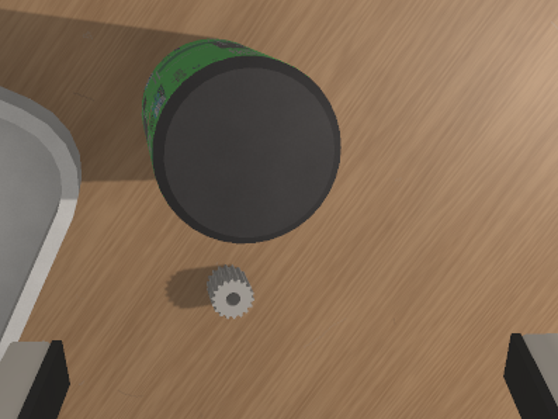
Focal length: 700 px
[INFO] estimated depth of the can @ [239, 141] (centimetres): 26.5
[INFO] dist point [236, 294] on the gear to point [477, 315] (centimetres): 16.1
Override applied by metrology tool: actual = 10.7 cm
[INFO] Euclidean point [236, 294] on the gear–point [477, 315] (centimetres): 10.7
